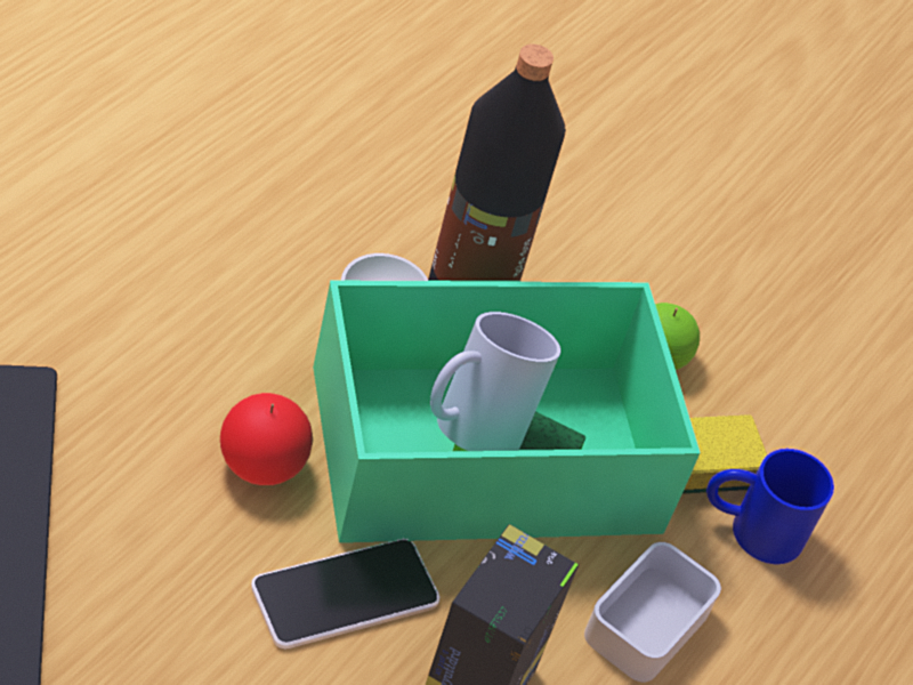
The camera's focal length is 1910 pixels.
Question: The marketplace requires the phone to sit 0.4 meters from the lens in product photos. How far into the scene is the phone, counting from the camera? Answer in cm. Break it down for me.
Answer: Physical span ≈ 14.9 cm
Edges: (263, 614), (426, 570)
Span in pixels = sqrt((426 - 263)^2 + (614 - 570)^2) = 169 px
Distance = focal length * physical span / span in pixels = 1910 * 14.9 / 169 = 168.4 cm
